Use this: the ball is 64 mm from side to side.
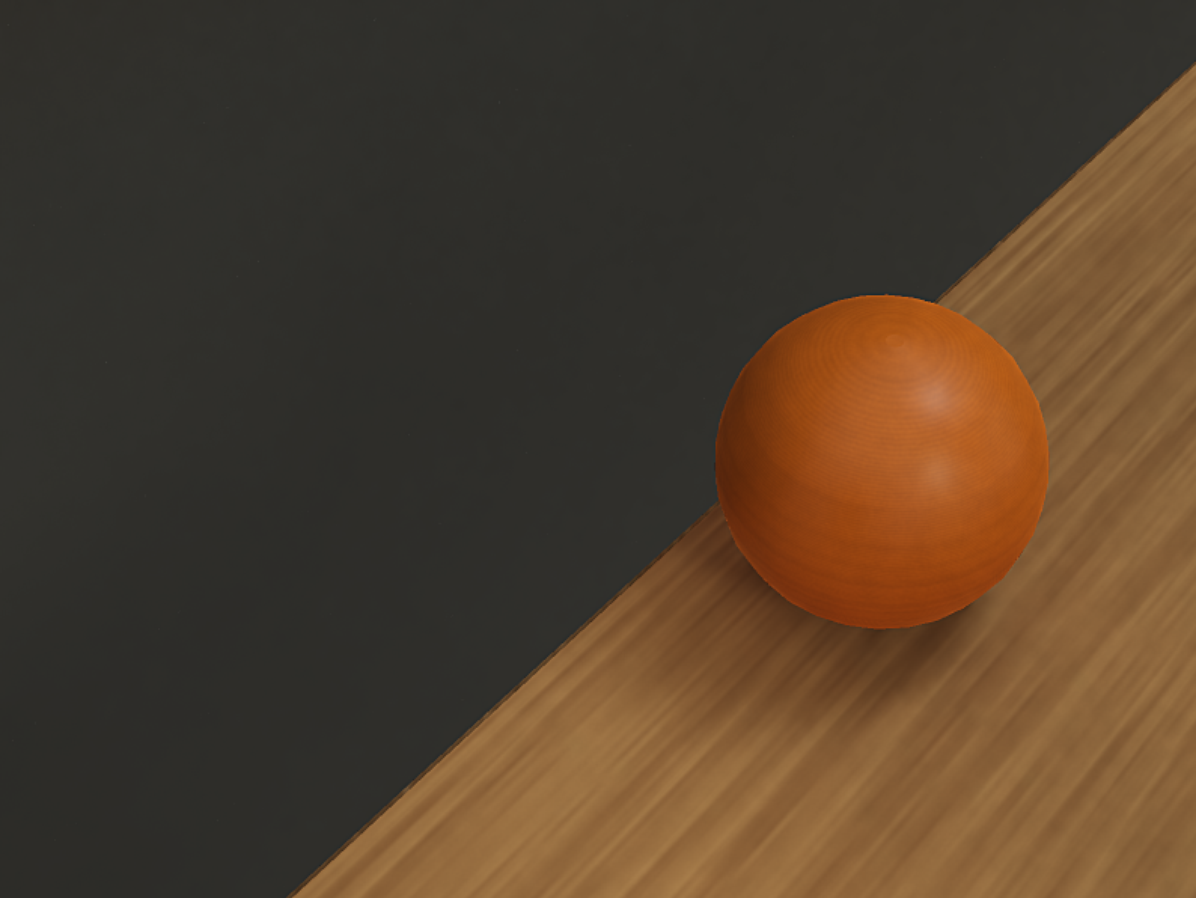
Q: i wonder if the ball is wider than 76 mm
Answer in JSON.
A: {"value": false}
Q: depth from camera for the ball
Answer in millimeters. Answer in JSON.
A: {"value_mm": 348}
